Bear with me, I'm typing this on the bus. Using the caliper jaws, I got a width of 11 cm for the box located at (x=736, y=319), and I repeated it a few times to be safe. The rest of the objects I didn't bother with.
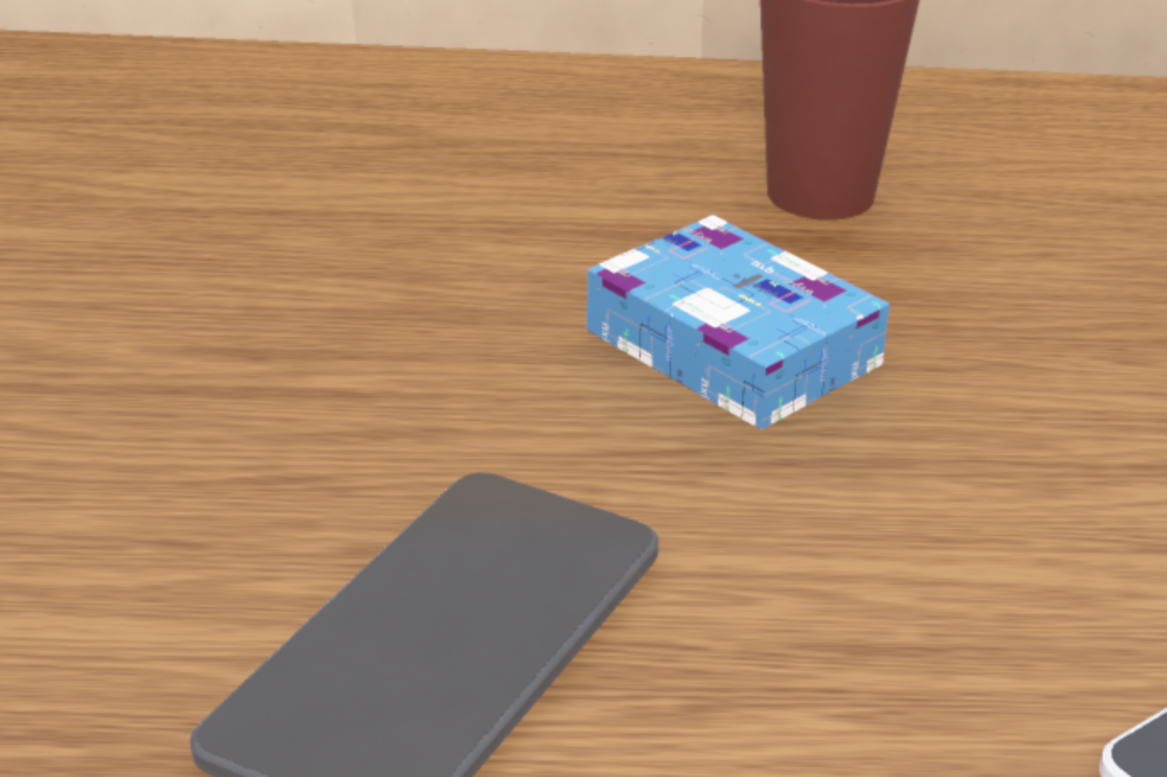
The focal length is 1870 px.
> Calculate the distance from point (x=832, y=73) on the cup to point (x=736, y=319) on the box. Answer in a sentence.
The segment joining point (x=832, y=73) on the cup and point (x=736, y=319) on the box has a length of 15 cm.
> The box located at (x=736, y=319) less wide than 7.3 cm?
No.
